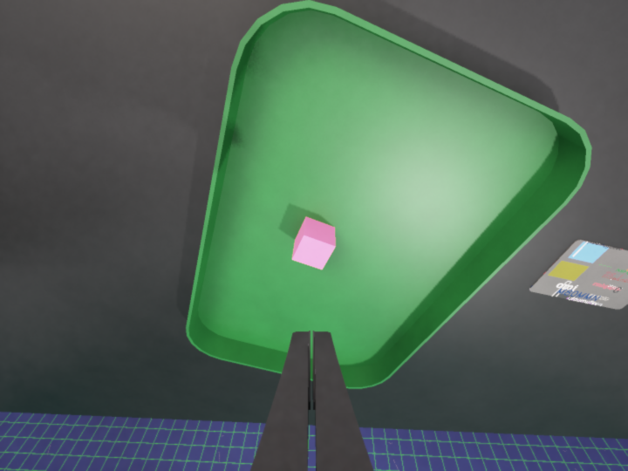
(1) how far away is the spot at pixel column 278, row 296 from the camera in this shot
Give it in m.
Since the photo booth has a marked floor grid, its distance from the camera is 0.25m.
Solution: 0.25 meters
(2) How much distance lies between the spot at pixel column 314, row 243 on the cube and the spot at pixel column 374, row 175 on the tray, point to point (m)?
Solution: 0.057 meters
